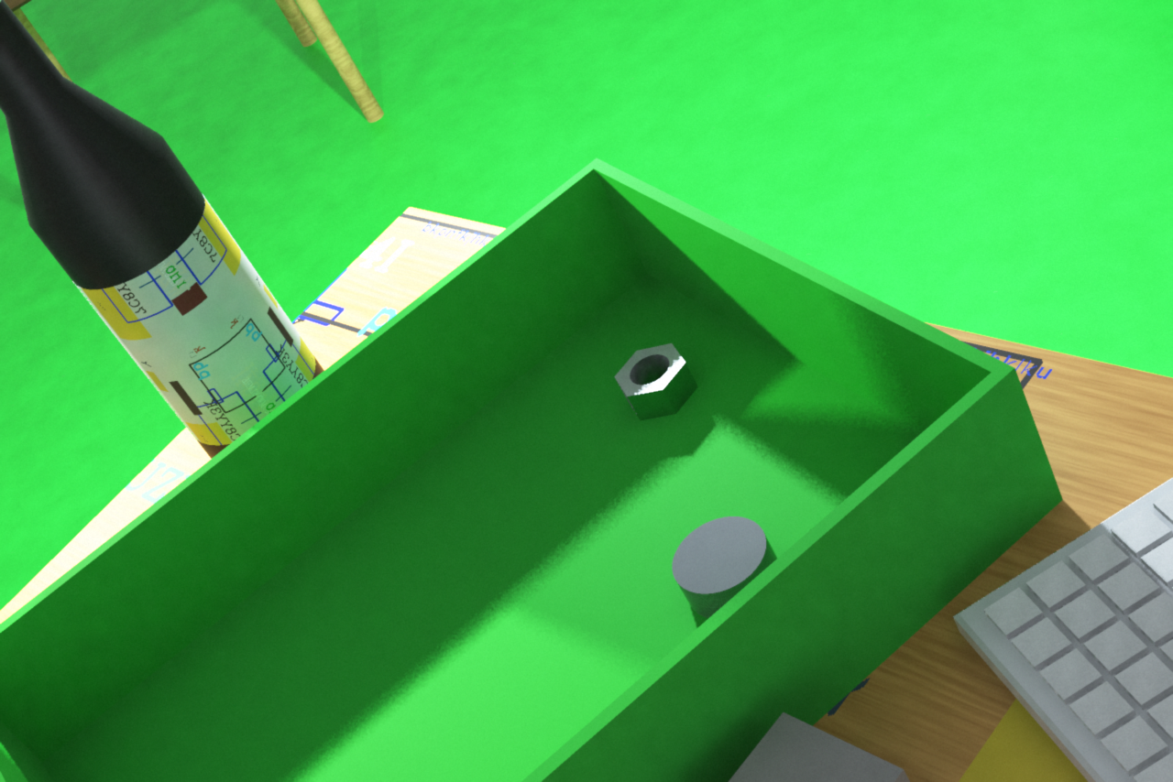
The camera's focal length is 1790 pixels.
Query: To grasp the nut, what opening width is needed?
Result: 32 mm, roughly.
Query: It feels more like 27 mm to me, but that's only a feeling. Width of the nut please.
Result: 32 mm wide.
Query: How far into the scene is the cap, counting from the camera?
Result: I'd estimate 740 mm.
